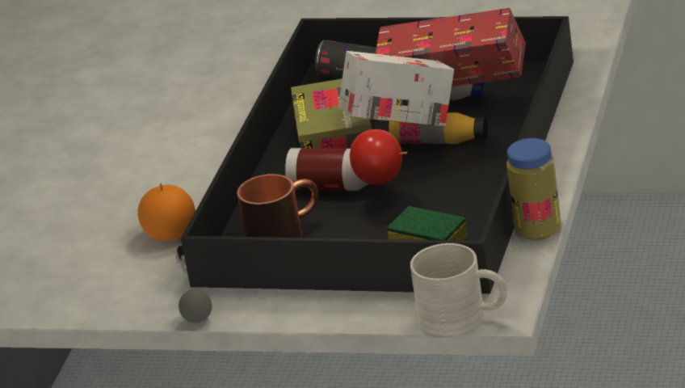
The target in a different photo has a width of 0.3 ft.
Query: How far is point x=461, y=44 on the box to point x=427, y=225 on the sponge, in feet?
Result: about 1 ft
